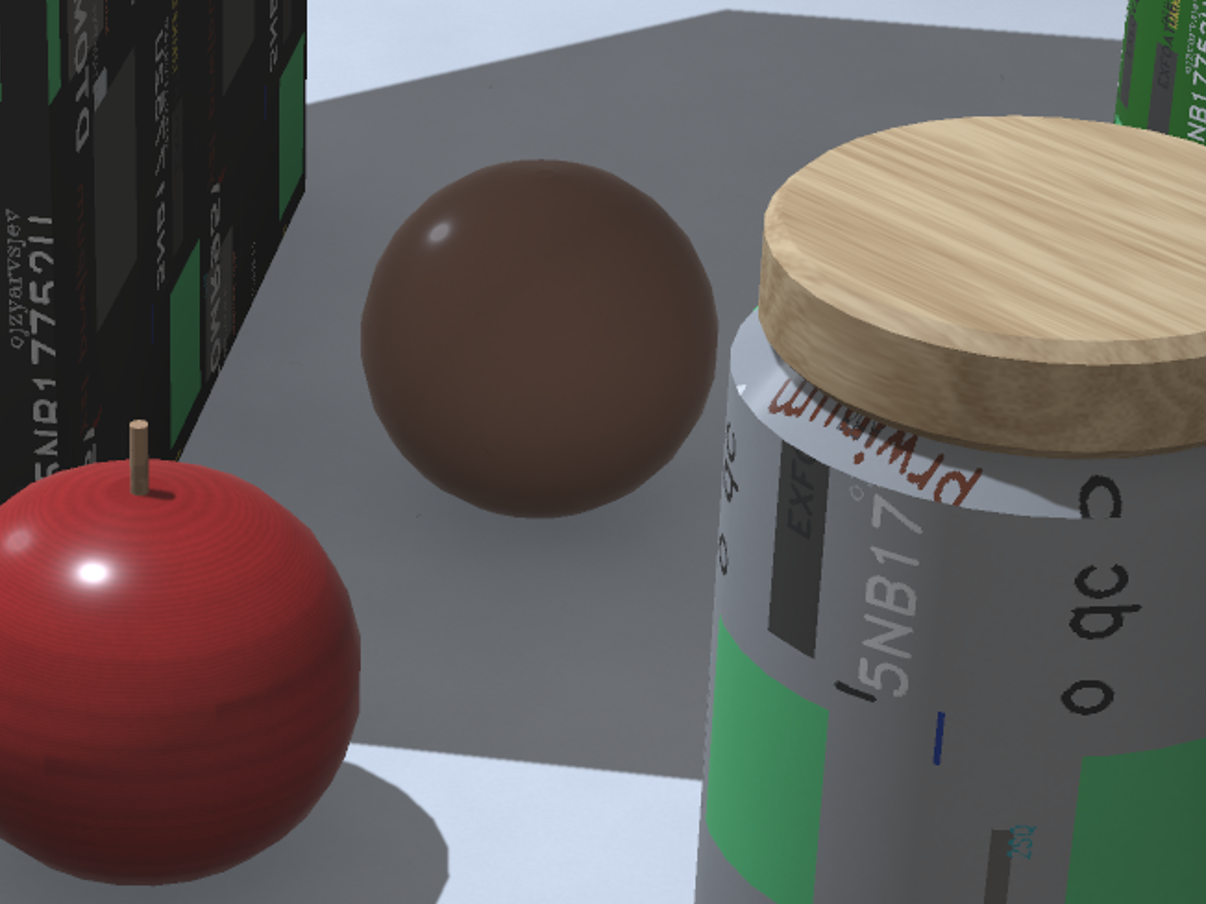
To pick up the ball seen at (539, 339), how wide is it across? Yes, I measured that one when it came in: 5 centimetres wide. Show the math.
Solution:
True size ≈ 5.0 cm (your figure)
There's nothing to calculate: the width is 5.0 cm.
